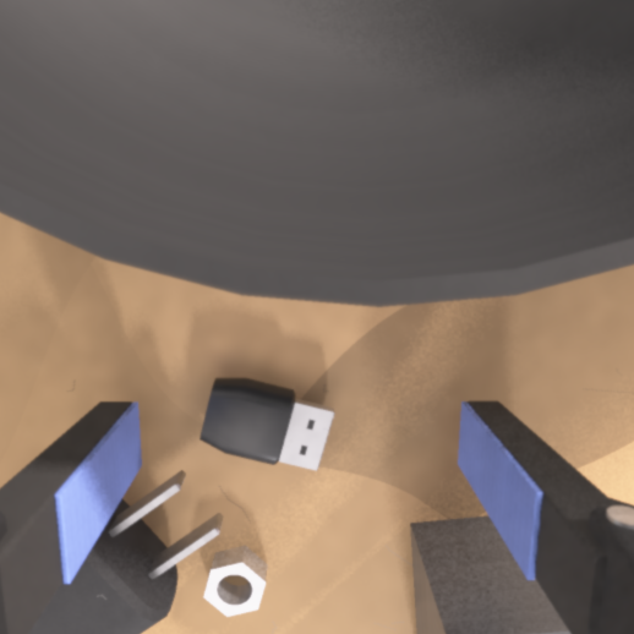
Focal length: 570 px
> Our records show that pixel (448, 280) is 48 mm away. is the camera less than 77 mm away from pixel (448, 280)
yes
